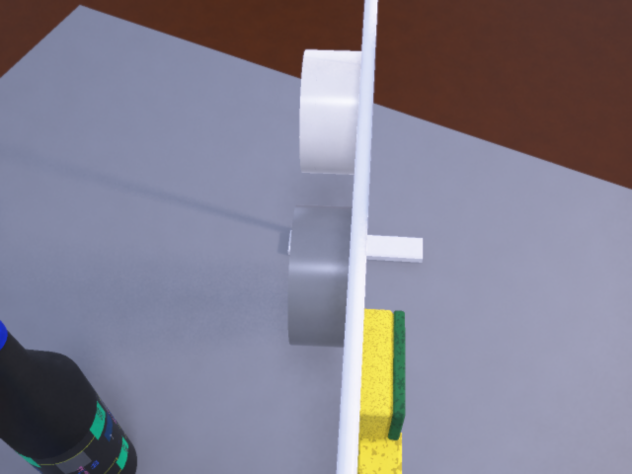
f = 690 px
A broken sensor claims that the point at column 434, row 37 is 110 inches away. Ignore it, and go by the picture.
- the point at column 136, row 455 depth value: 27.5 inches.
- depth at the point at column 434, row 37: 90.1 inches.
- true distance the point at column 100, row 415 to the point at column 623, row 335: 21.9 inches.
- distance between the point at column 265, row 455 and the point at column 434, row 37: 73.8 inches.
